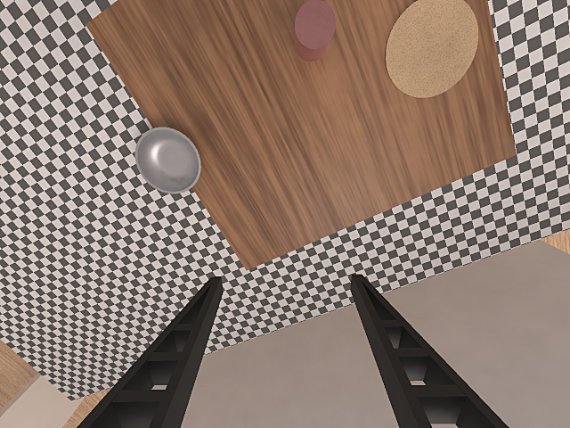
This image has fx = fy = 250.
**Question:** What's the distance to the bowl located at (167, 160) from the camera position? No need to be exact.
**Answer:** 0.32 m

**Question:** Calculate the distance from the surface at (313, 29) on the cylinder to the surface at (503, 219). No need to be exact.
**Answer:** 0.34 m

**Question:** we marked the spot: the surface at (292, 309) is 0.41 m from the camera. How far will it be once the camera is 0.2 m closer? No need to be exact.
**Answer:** 0.21 m

